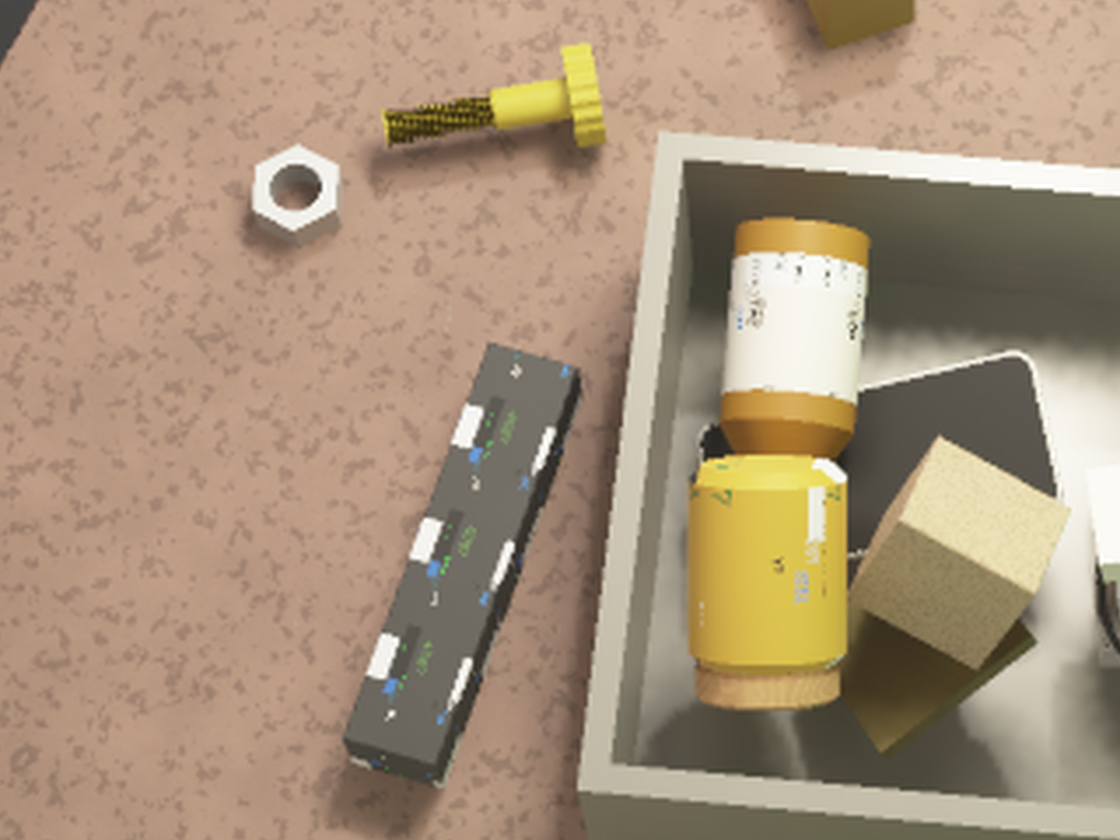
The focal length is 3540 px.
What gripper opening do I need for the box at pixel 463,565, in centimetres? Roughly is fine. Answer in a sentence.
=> My estimate is 5 cm.
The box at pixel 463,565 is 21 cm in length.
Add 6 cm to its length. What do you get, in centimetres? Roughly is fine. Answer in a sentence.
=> Going by the figure you gave, it's 27 cm.
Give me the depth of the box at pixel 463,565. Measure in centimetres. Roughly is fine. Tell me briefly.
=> 165 cm.
